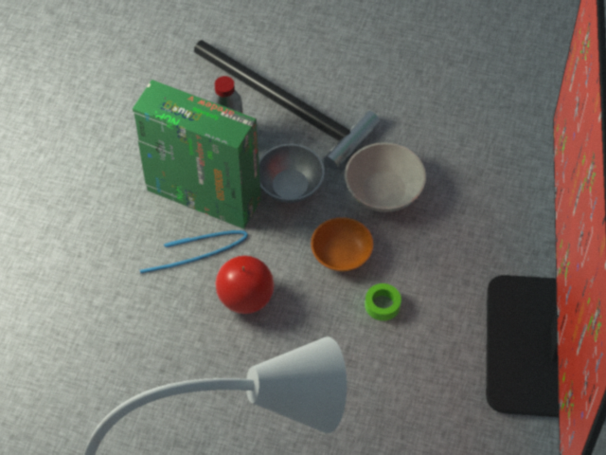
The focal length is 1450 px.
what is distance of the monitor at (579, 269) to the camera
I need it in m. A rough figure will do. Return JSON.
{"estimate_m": 1.8}
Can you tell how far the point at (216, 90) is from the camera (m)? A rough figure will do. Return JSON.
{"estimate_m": 2.1}
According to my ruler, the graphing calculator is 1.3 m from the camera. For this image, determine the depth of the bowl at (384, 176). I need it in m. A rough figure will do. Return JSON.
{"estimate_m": 2.2}
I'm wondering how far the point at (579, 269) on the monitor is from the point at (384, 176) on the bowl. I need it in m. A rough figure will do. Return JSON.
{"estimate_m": 0.5}
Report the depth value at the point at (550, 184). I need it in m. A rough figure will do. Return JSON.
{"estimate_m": 2.2}
